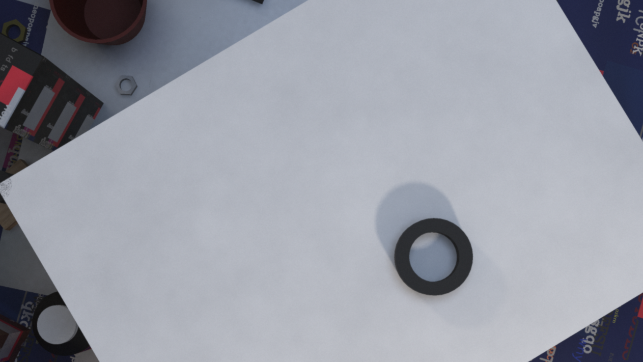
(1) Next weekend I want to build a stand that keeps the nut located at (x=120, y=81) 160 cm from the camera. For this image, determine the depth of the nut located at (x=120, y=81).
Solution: approx. 134.1 cm
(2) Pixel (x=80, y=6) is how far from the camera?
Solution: approx. 133.6 cm
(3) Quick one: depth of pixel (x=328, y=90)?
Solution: approx. 102.4 cm
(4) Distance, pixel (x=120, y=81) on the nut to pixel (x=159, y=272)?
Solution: approx. 36.2 cm
